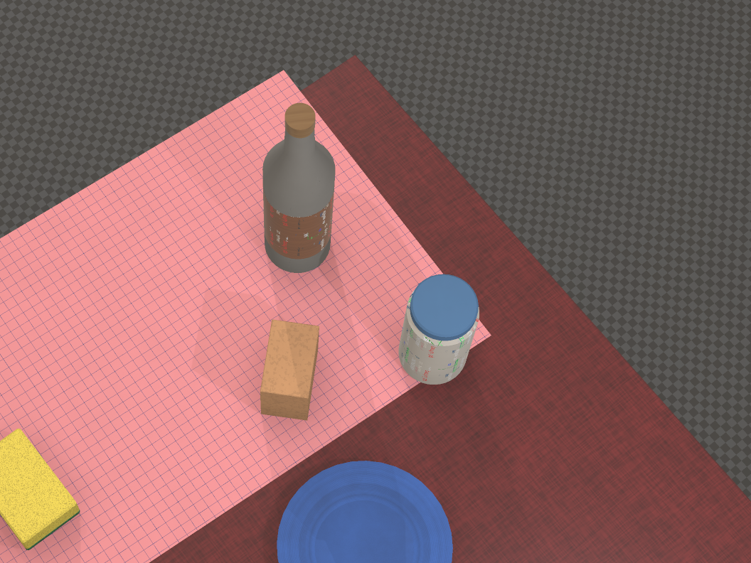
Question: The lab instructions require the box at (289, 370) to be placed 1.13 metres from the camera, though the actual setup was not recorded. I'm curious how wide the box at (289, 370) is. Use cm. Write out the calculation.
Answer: Depth ~ 169.0 cm
Edges: (264, 366), (313, 373)
Span in the image = sqrt((313 - 264)**2 + (373 - 366)**2) = 49 px
Focal length ~ 1590 px
Real span = depth * span in the image / focal length = 169.0 * 49 / 1590 = 5.2 cm
